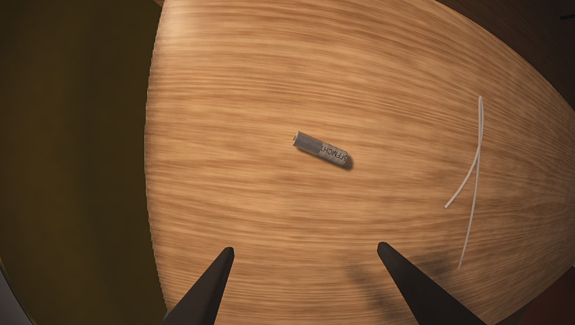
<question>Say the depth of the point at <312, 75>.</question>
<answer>19.7 cm.</answer>
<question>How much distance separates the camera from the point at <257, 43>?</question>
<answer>18.8 cm.</answer>
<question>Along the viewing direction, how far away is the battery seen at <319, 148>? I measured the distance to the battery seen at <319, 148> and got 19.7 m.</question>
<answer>I think there's been a mix-up: it looks like 19.7 cm, not 19.7 m.</answer>
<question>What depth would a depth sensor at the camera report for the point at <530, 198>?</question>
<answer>25.3 cm.</answer>
